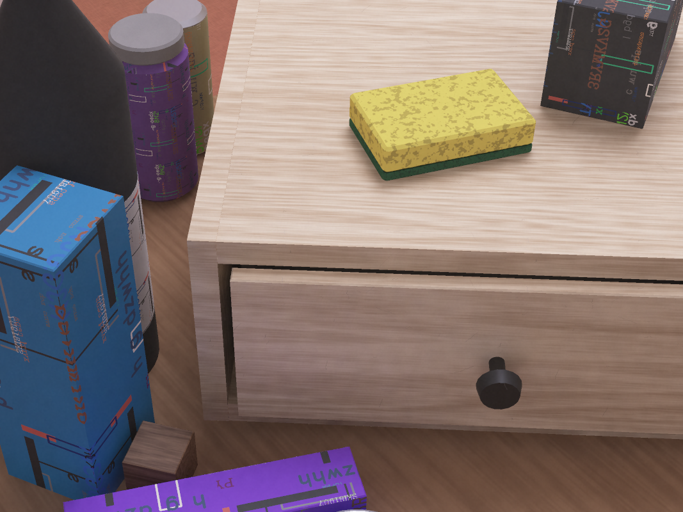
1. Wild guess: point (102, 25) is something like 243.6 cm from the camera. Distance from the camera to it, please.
244.8 cm
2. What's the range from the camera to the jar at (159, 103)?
86.9 cm
